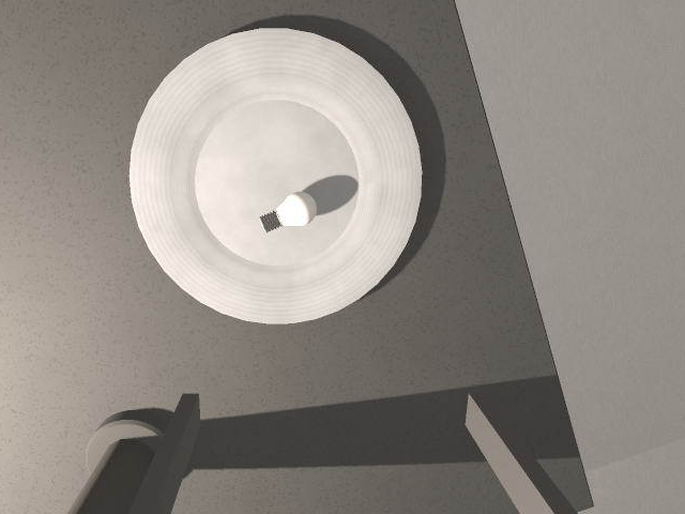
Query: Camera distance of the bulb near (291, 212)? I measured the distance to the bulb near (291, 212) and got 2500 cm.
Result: About 37.9 cm, going by the photo. Is 2500 cm a typo?
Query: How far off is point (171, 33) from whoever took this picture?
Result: 36.5 cm
